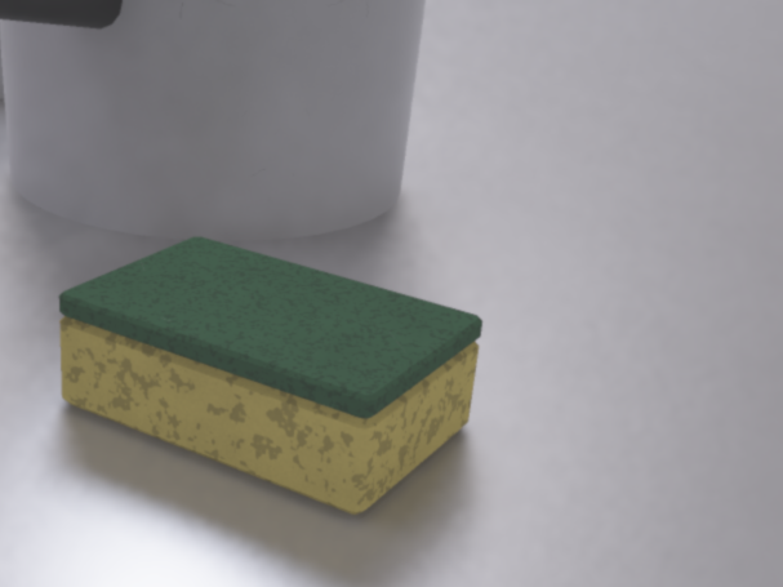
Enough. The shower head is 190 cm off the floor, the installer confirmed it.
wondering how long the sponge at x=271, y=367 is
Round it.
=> about 11 cm
